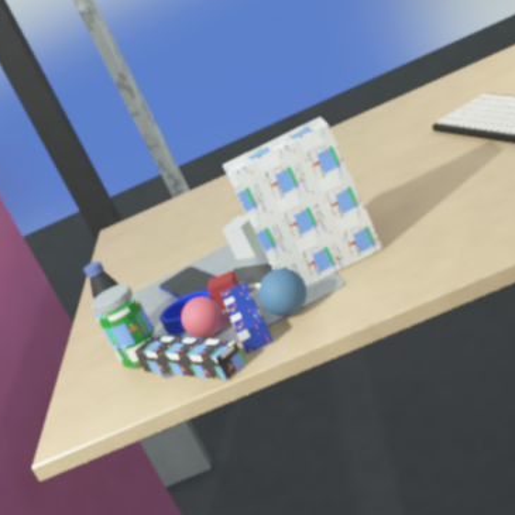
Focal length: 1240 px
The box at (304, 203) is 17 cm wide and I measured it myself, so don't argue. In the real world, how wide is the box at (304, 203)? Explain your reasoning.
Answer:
True size ≈ 17.0 cm (from the question)
So the width is 17.0 cm.
